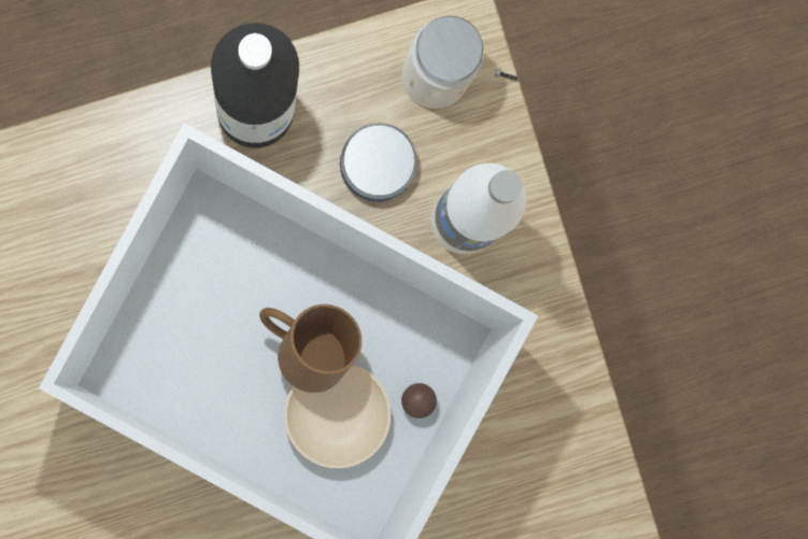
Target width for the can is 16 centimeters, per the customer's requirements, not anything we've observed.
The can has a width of 8 centimeters.
